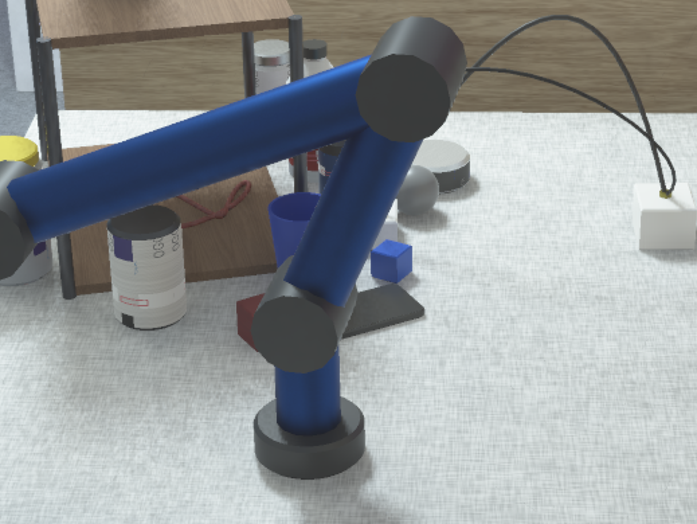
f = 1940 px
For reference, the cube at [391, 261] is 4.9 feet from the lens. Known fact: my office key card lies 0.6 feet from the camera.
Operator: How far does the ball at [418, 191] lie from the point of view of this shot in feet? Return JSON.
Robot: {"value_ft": 5.2}
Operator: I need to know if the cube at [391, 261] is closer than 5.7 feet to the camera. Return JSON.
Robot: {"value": true}
